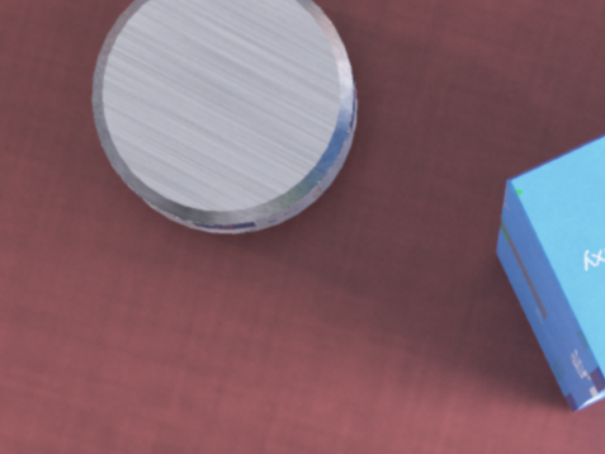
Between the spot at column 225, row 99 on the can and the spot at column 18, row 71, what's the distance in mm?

Just about 82 millimeters.

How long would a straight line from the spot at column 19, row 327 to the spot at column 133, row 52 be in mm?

Somewhere around 103 millimeters.

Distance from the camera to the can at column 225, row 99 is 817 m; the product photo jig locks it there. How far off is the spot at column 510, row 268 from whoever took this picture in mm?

Roughly 803 millimeters from the viewpoint.

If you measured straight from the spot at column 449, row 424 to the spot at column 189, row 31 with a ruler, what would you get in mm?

About 156 millimeters, straight-line.

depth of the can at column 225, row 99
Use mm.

Roughly 817 millimeters. The 817 m figure must have the wrong number or unit.

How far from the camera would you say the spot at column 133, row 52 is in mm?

It's 821 millimeters away.

